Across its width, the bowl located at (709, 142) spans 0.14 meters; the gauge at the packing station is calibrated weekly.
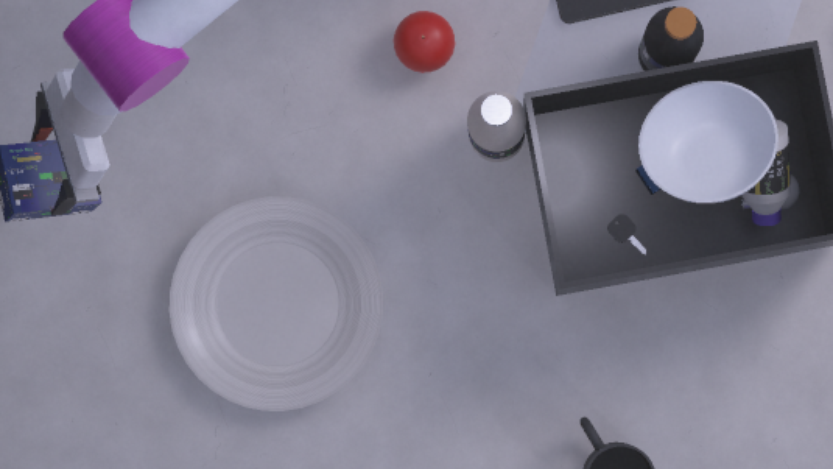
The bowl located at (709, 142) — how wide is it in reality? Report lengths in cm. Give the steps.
True size ≈ 14.0 cm, as given
No estimate is needed, so the answer is 14.0 cm.
